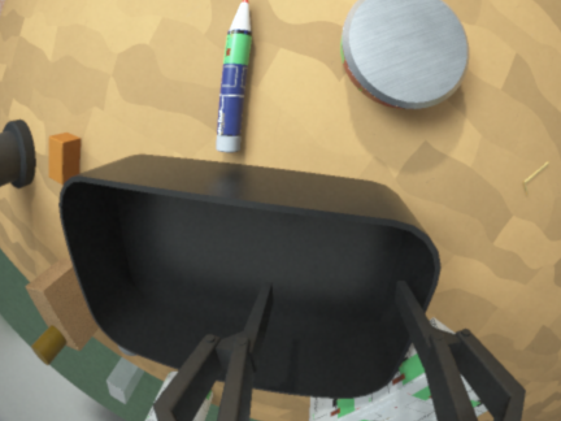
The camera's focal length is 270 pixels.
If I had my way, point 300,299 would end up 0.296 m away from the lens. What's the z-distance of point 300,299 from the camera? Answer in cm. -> 24.5 cm
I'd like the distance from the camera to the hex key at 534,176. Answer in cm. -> 16.5 cm
